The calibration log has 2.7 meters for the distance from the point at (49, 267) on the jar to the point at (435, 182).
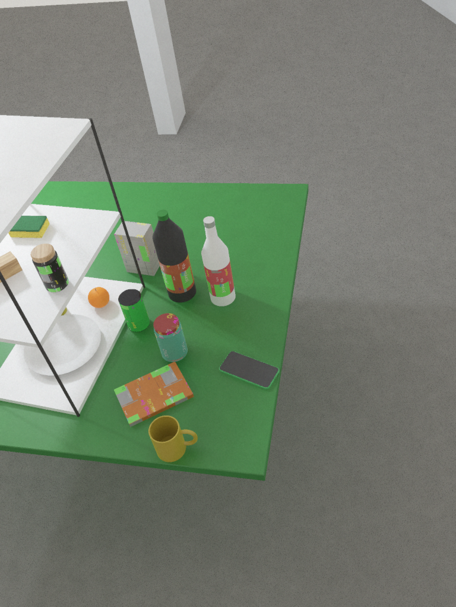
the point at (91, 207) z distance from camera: 2.56 meters
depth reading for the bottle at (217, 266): 1.94 meters
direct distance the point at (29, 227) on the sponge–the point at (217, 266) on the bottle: 0.6 meters
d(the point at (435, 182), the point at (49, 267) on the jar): 2.7 meters
